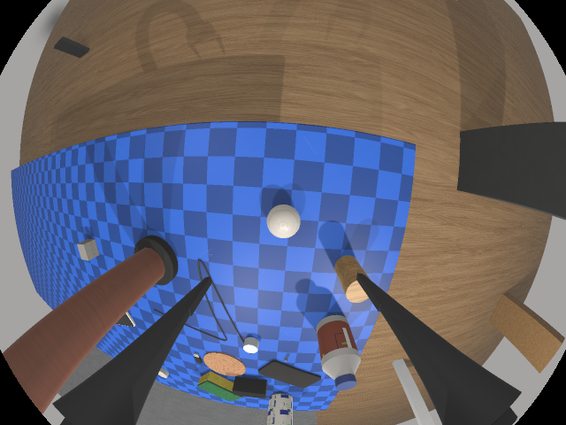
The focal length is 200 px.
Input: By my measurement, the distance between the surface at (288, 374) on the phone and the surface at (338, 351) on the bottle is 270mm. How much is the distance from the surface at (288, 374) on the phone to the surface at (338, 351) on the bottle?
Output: 270mm
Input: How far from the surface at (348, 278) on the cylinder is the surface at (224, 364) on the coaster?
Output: 465mm
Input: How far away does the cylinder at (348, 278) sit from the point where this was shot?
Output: 284mm
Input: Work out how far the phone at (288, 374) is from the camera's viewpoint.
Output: 428mm
